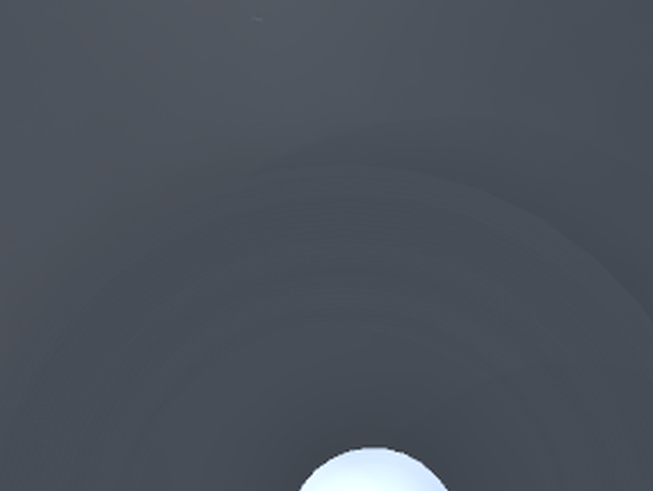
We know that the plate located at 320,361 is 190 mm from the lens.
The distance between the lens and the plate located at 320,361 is 190 mm.
